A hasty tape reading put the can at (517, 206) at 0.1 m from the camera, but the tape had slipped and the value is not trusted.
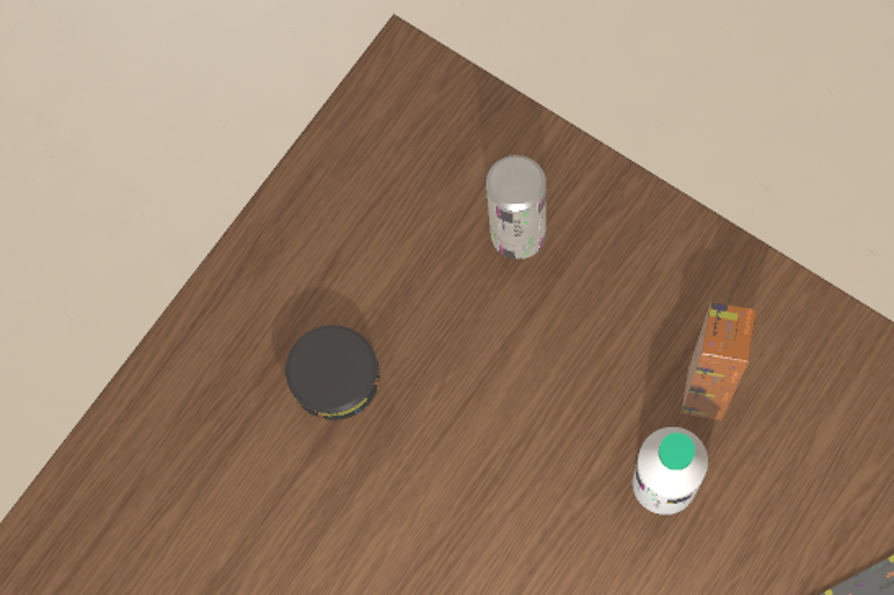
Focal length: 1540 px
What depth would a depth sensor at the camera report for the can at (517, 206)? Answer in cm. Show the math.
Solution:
Physical span ≈ 5.1 cm
Edges: (488, 207), (545, 207)
Span in pixels = 545 - 488 = 57 px
Depth = focal length * physical span / span in pixels = 1540 * 5.1 / 57 = 137.8 cm
